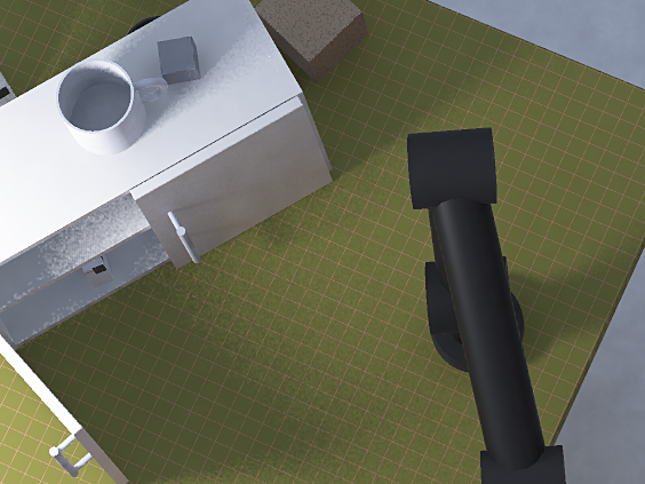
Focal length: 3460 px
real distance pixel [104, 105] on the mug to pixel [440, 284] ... 0.45 meters
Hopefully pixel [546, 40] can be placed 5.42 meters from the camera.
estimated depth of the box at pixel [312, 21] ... 4.34 meters
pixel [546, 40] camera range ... 5.32 meters
